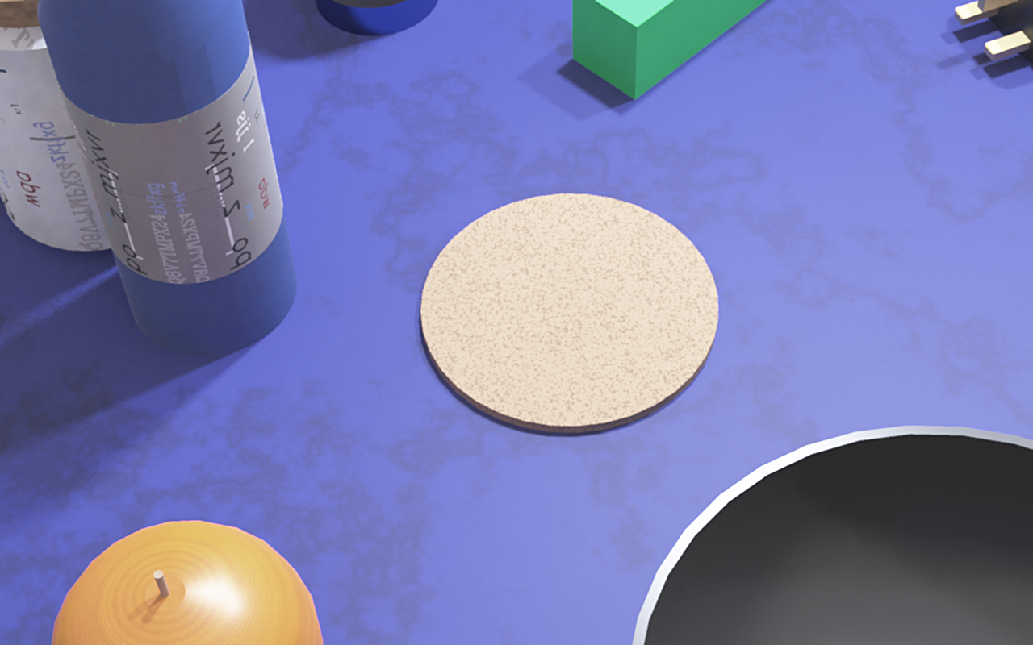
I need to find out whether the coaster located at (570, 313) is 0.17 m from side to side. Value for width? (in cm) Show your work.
Distance from the camera ≈ 62.7 cm
Opposite edges: (421, 313), (717, 313)
Size in pixels = 717 - 421 = 296 px
Focal length ≈ 1790 px
True size = distance from the camera × size in pixels / focal length = 62.7 × 296 / 1790 = 10.4 cm
